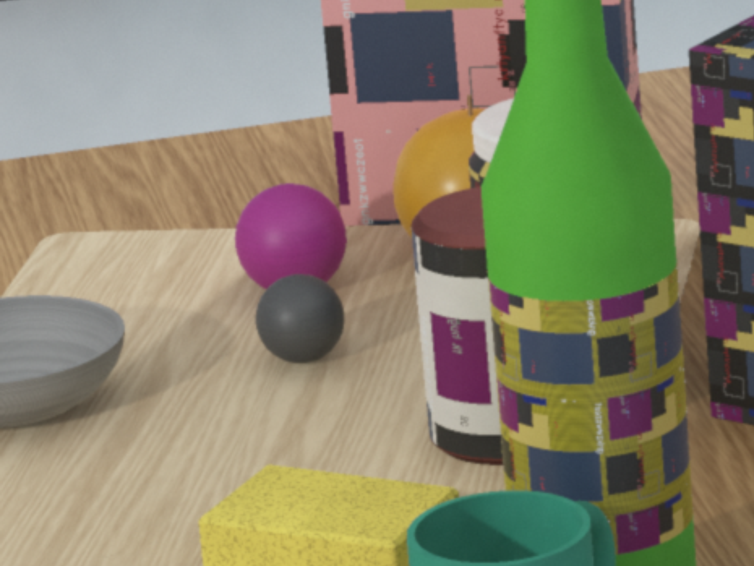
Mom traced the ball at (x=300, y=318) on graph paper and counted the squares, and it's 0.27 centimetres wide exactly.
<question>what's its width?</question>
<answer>About 4 centimetres, going by the photo. Is 0.27 centimetres a typo?</answer>
